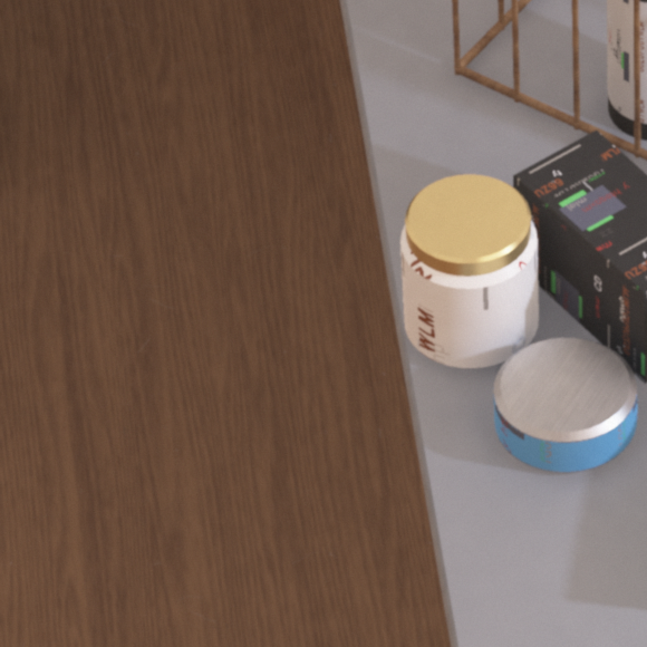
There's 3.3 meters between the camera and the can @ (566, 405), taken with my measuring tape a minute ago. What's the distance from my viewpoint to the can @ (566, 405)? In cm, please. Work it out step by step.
Distance from the camera = 330.0 cm, as given
No estimate is needed, so the answer is 330.0 cm.
